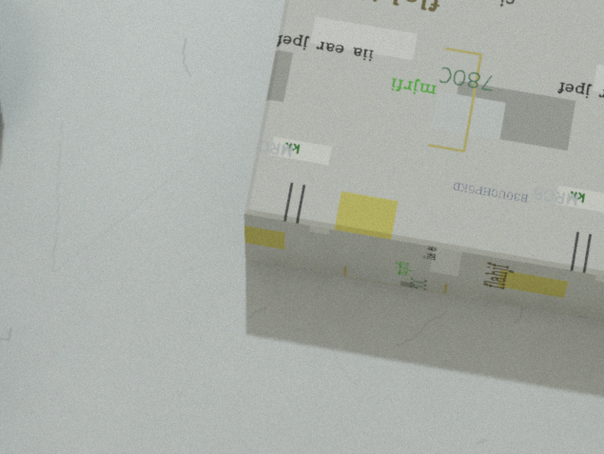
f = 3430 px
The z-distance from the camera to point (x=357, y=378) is 647 millimetres.
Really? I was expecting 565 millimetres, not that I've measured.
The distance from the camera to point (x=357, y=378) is 647 millimetres.
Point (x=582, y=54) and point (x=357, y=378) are 74 millimetres apart.
